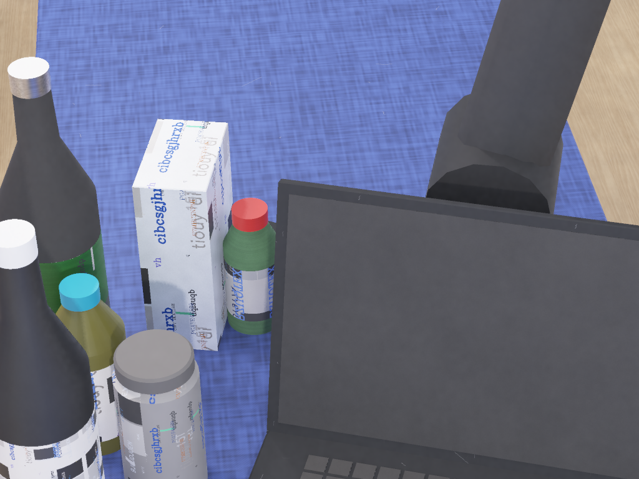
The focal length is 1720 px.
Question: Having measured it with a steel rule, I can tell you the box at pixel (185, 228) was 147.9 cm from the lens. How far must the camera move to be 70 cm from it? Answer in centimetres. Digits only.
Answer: 77.9

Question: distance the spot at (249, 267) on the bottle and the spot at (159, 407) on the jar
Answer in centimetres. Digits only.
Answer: 23.4

